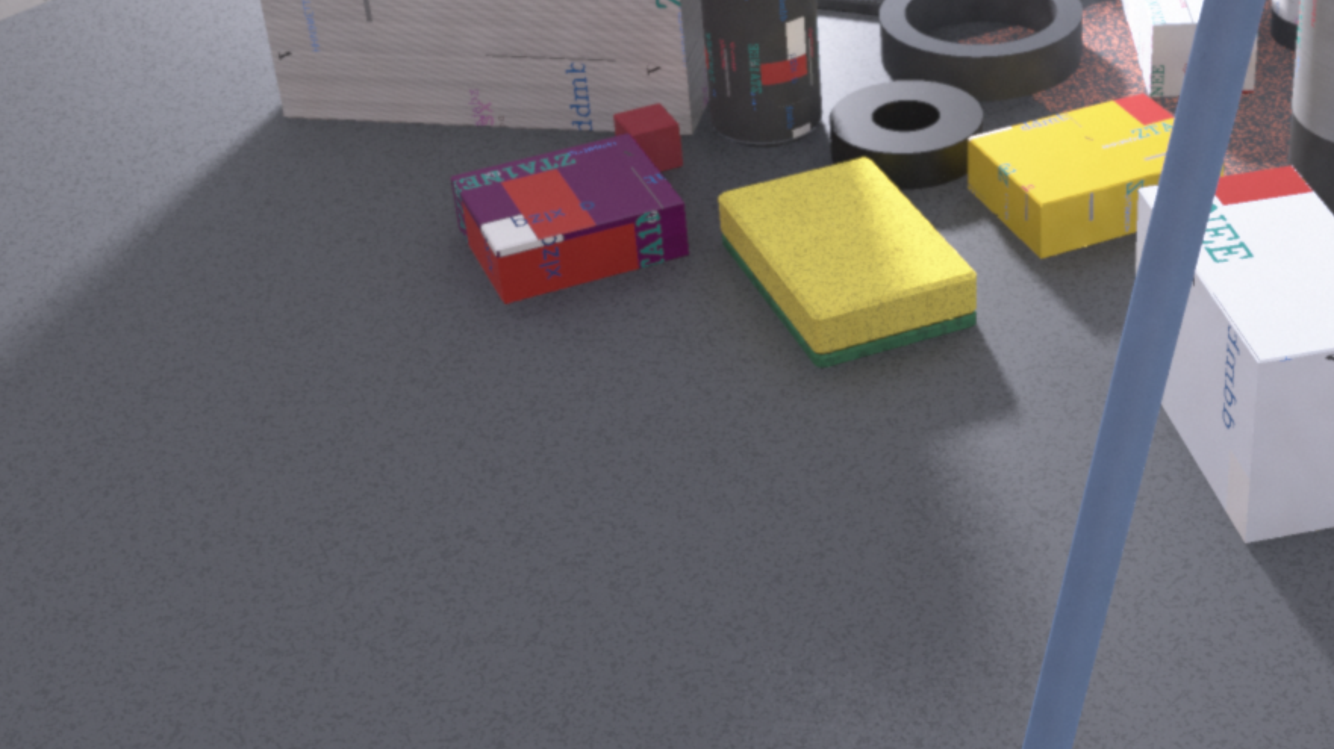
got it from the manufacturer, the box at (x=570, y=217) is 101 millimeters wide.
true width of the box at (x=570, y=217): 101 millimeters.
